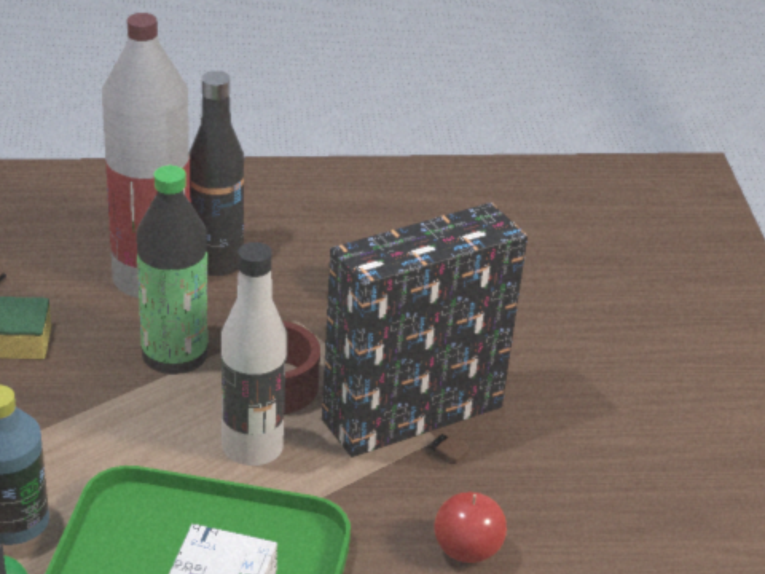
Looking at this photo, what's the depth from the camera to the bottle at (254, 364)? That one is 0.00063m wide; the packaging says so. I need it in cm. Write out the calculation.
0.00063m can't be right, so I'll go by the picture.
Physical span ≈ 5.7 cm
Opposite edges: (222, 353), (284, 353)
Apparent span = 284 − 222 = 62 px
Focal length ≈ 1590 px
Distance from the camera = focal length × physical span / apparent span = 1590 × 5.7 / 62 = 146.2 cm
